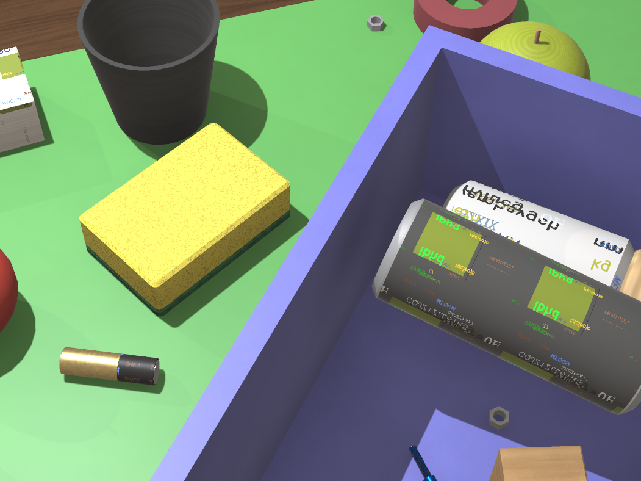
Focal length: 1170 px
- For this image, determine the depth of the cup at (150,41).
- It's roughly 28.2 inches from the lens.
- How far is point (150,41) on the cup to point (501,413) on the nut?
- I'd say 12.3 inches.
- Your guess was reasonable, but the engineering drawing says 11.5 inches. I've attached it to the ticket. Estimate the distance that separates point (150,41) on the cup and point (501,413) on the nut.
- 11.5 inches, as you mentioned.
